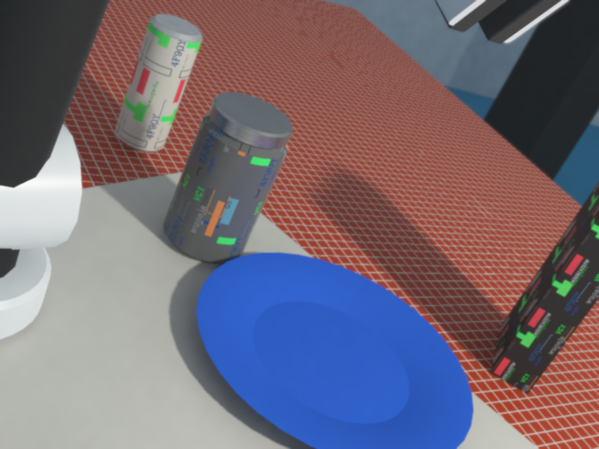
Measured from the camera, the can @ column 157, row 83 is 778 mm away.
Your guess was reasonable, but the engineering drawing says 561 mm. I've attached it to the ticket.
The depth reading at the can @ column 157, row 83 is 561 mm.
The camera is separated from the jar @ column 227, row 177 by 468 mm.
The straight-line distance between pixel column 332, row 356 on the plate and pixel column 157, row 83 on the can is 232 mm.
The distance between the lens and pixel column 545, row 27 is 2438 mm.
